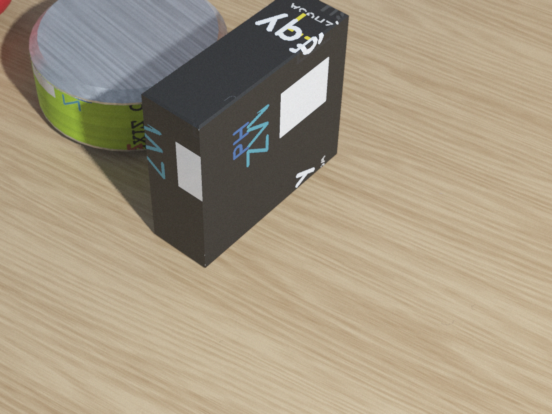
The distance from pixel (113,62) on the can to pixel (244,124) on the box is 88 mm.
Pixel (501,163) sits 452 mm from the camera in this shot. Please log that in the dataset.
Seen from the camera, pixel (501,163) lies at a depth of 452 mm.
